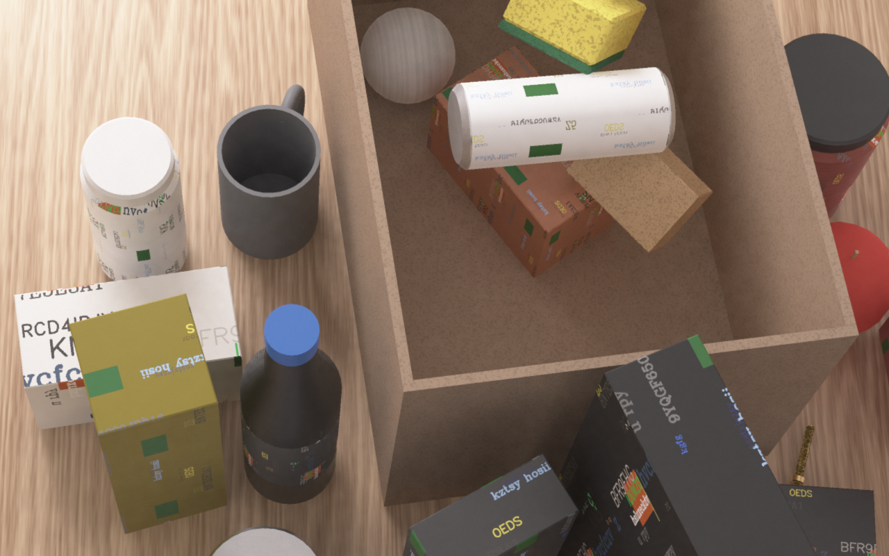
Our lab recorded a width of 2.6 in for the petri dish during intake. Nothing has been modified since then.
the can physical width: 2.1 in.
